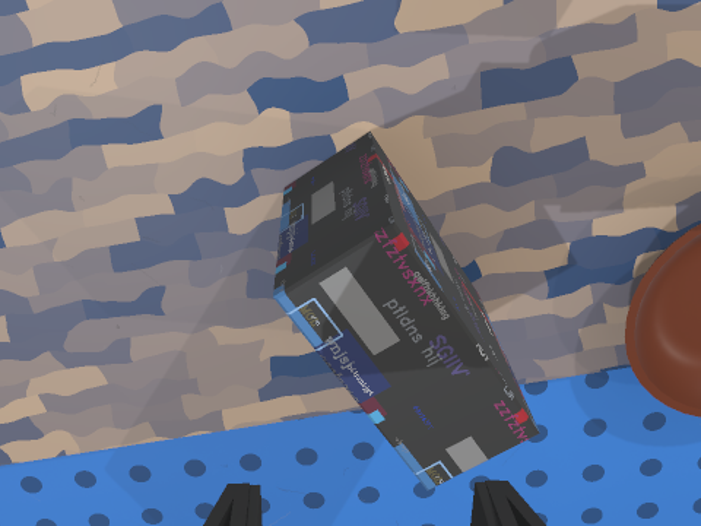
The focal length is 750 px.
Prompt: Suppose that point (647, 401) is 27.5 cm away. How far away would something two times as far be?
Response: 55 cm

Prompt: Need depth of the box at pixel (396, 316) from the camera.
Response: 16.7 cm

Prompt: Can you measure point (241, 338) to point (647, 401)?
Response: 14.7 cm

